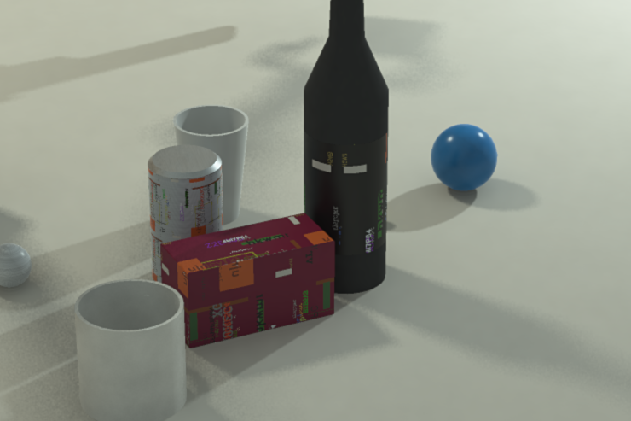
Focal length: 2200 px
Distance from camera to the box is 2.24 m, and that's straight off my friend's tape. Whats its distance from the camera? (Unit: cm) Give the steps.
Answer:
Depth: about 224.0 cm (from the question)
So the depth is 224.0 cm.
